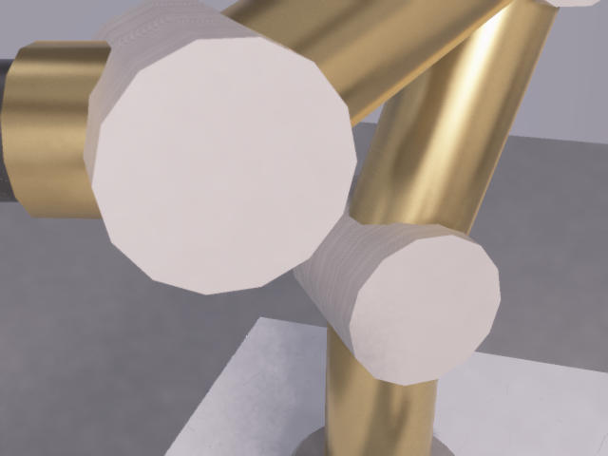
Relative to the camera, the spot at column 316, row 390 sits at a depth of 28 inches.
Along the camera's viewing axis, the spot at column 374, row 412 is 19.6 inches out.
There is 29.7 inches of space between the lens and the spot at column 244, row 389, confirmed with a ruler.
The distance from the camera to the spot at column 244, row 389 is 29.7 inches.
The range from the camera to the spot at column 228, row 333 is 107 inches.
